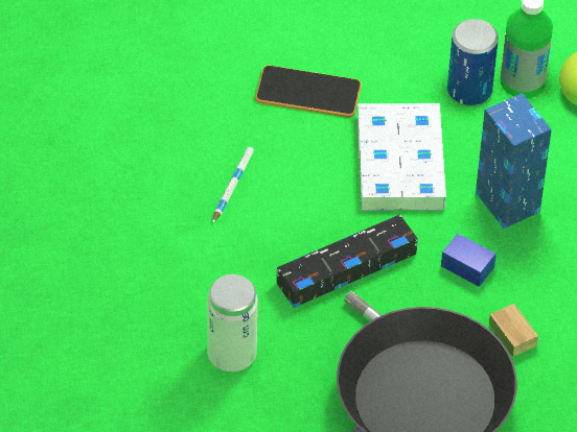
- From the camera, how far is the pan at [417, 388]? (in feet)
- 13.2 feet.
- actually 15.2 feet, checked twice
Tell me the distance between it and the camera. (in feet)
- 15.2 feet.
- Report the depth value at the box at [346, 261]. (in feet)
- 15.5 feet.
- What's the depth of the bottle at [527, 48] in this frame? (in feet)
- 16.1 feet.
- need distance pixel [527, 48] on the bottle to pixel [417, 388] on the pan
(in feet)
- 2.1 feet.
